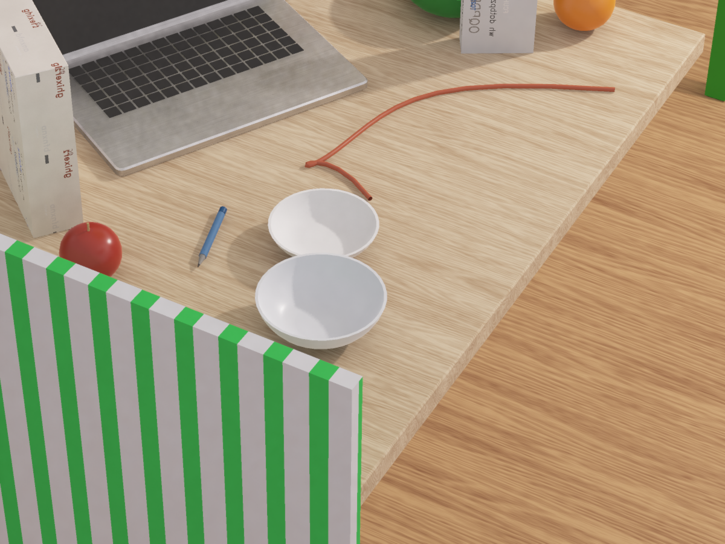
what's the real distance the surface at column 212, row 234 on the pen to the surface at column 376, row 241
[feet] 0.6 feet
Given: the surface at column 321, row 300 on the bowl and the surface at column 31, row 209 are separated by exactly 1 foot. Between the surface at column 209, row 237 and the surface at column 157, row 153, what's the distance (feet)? 0.5 feet
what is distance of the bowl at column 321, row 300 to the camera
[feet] 6.8 feet
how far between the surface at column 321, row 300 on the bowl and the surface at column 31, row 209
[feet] 1 foot
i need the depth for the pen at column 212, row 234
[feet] 7 feet
